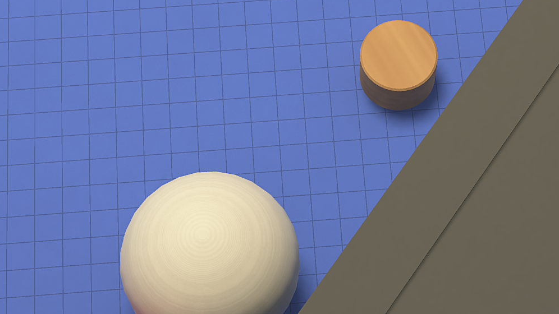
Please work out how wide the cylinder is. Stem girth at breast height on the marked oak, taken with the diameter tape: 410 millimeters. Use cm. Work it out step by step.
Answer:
Distance ≈ 60.6 cm
Edges: (360, 64), (436, 66)
Size in the image = sqrt((436 - 360)^2 + (66 - 64)^2) = 76 px
Focal length ≈ 1510 px
Physical size = distance * size in the image / focal length = 60.6 * 76 / 1510 = 3.1 cm
